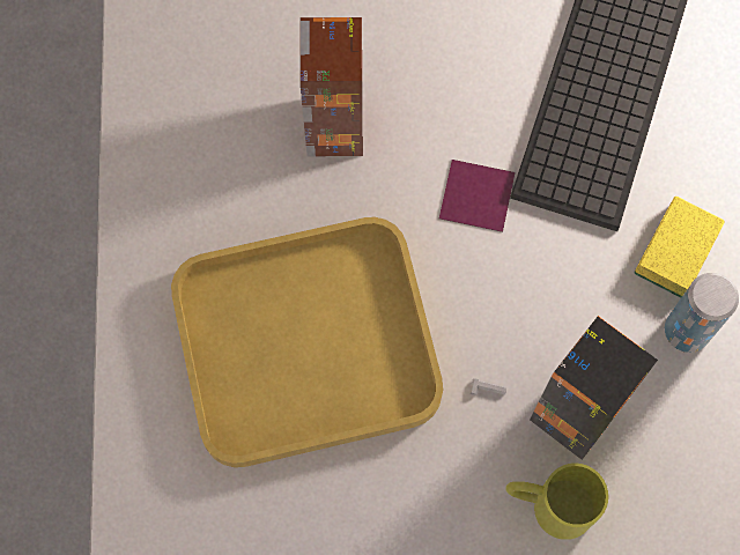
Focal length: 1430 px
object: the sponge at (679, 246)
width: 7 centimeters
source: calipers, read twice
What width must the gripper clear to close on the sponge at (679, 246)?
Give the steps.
True size = 7.0 cm (your figure)
Answer: 7.0 cm
